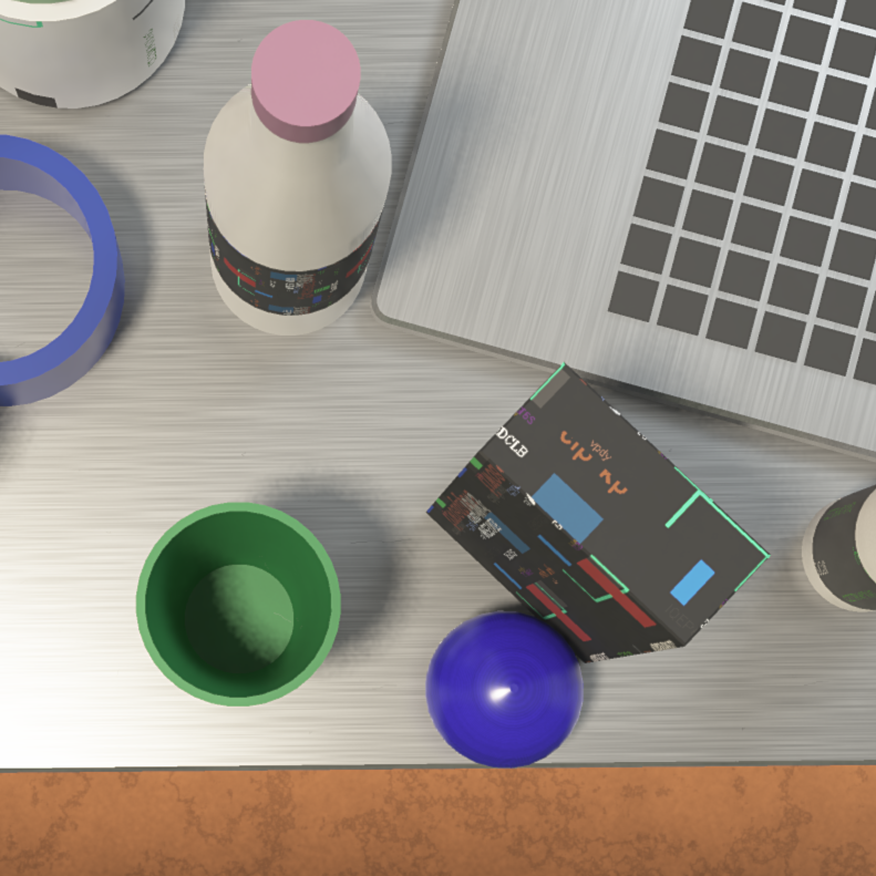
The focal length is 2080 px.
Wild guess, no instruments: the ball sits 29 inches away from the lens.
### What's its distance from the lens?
28.5 inches

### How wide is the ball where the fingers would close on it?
2.2 inches

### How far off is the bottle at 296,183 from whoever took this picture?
24.5 inches

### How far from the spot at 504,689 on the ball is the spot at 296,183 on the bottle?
8.1 inches

